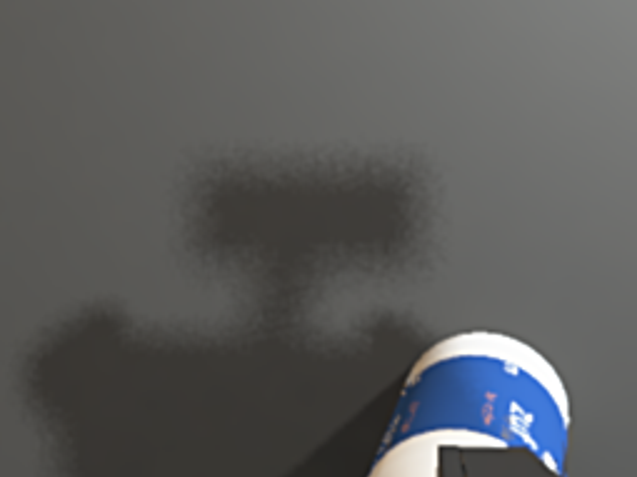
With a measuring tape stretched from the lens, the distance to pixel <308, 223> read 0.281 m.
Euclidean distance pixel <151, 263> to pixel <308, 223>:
0.052 m
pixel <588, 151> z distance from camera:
0.255 m
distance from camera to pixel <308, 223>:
0.281 m
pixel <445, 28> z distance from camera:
0.256 m
